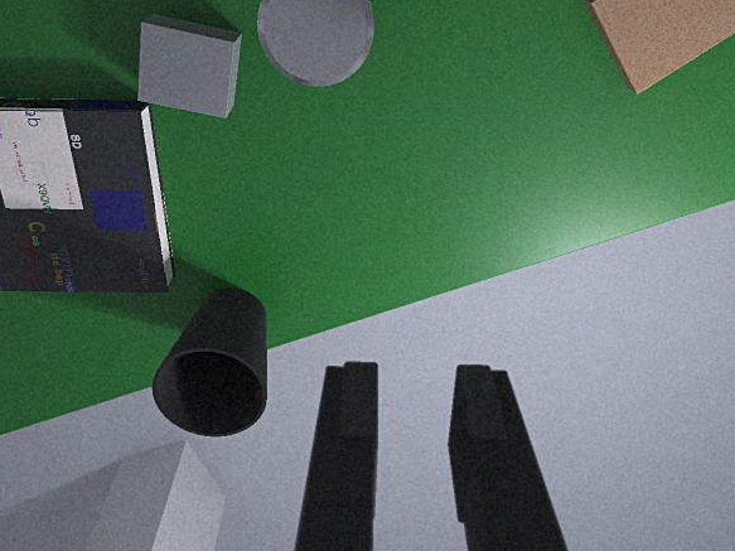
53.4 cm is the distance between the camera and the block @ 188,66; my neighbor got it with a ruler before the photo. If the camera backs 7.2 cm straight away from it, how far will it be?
60.6 cm
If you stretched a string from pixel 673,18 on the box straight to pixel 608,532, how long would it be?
191.7 cm
